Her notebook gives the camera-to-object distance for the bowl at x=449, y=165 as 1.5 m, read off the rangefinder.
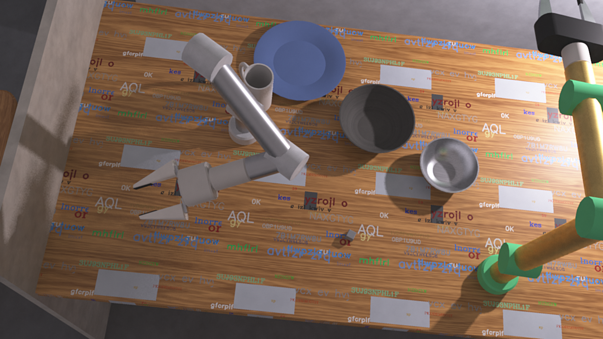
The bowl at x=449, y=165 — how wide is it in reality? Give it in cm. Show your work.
Distance ≈ 150.0 cm (given)
Edge pixels: (420, 165), (478, 165)
Size in the image = 478 - 420 = 58 px
Focal length ≈ 660 px
Real size = distance × size in the image / focal length = 150.0 × 58 / 660 = 13.2 cm
